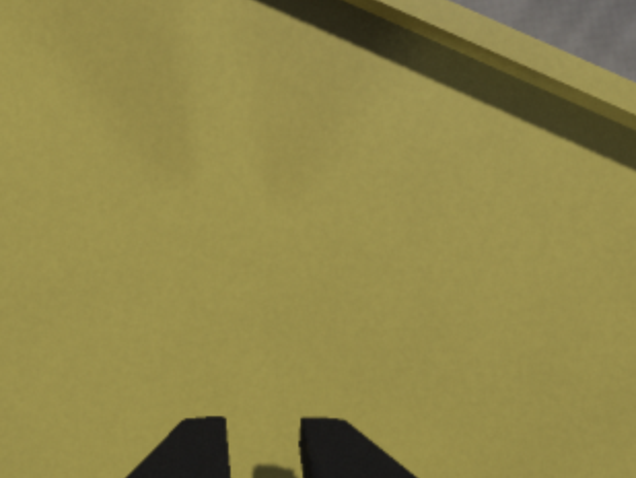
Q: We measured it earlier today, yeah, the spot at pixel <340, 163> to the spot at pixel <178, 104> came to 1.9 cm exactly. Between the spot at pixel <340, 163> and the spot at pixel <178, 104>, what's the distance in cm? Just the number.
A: 1.9
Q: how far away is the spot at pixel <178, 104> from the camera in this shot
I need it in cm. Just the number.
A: 13.2
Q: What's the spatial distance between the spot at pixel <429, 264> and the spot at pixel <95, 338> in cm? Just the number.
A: 3.7
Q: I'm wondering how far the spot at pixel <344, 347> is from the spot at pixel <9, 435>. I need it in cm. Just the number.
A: 3.9
